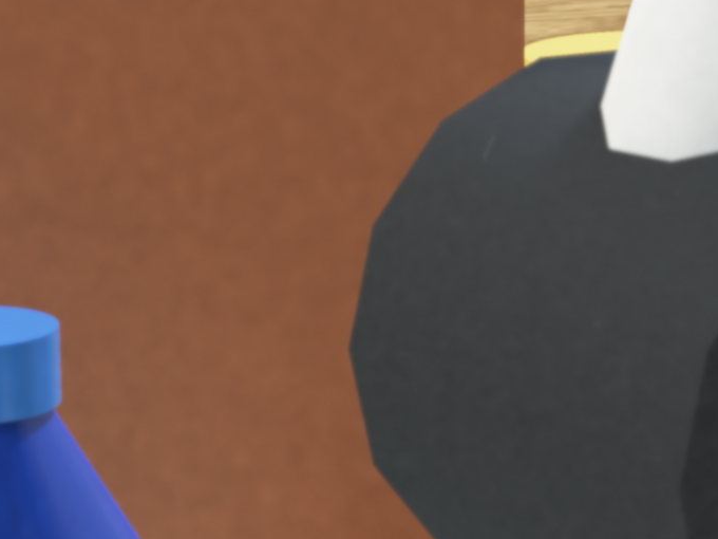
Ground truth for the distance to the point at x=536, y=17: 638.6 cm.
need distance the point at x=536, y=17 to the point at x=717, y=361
Straight line: 565.4 cm.
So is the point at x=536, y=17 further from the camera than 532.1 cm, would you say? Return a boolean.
true
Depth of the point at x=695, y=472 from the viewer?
The camera is 75.1 cm from the point at x=695, y=472.
